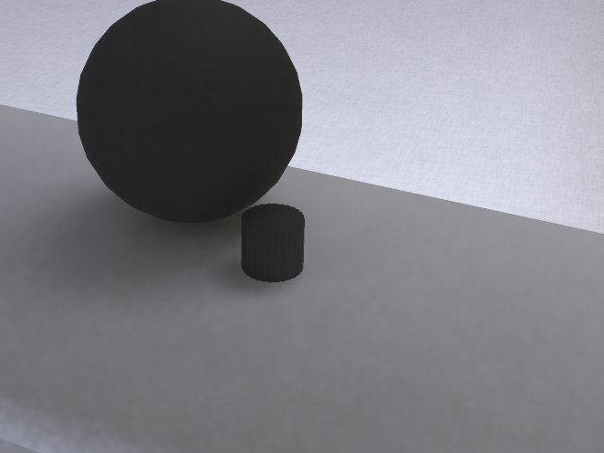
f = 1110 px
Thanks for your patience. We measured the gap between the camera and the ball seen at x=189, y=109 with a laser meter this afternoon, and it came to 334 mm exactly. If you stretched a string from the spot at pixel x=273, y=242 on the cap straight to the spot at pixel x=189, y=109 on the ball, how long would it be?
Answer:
48 mm
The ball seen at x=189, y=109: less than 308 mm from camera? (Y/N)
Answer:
N
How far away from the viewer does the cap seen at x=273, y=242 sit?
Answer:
340 mm
